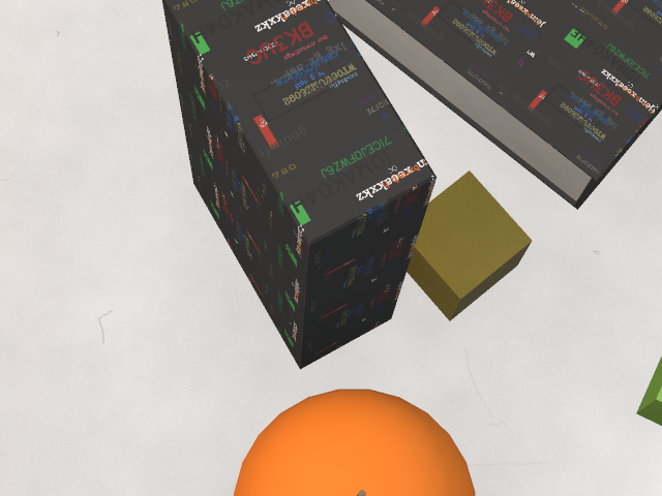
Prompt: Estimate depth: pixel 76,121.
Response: approximately 0.578 meters

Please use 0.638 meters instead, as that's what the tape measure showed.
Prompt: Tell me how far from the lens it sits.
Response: 0.638 meters

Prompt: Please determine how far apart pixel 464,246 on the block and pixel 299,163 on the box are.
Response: approximately 0.163 meters

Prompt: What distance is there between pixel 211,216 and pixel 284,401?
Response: approximately 0.085 meters

